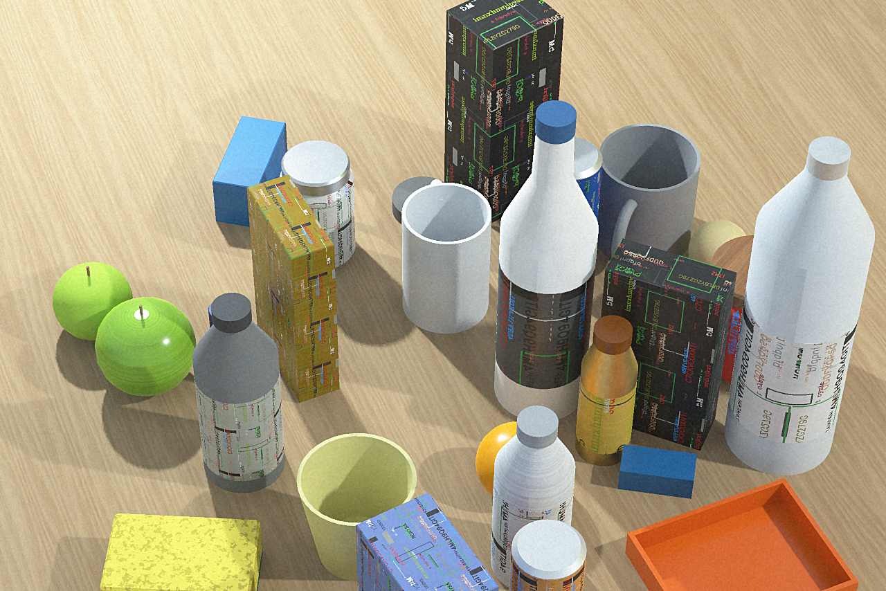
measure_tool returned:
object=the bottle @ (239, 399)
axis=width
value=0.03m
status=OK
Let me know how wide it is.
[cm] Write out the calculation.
Real span ≈ 3.0 cm (as stated)
So the width is 3.0 cm.
